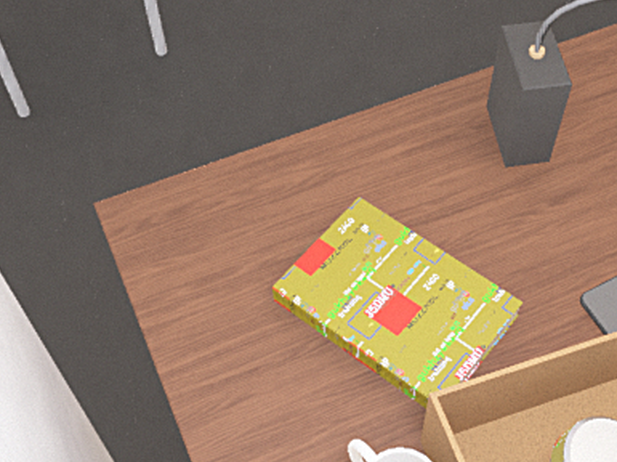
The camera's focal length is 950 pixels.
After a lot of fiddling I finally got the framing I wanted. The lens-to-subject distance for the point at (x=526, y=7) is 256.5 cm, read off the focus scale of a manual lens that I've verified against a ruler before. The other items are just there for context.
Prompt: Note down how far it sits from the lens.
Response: 256.5 cm.

